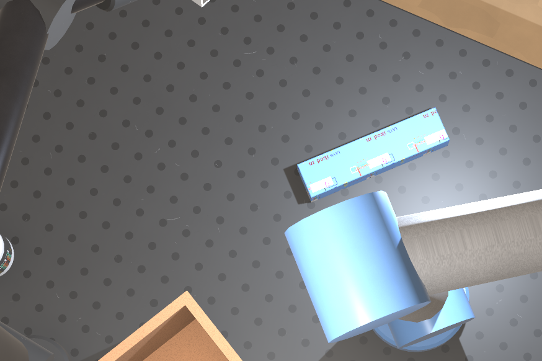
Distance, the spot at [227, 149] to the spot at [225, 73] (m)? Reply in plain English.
Around 0.09 m.
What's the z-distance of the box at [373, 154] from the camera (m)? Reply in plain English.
Maybe 2.13 m.
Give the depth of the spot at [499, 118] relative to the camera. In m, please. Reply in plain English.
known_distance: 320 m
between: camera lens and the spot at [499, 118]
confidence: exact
Roughly 2.17 m. The 320 m figure must have the wrong number or unit.
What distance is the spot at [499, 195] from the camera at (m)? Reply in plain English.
Estimated at 2.15 m.
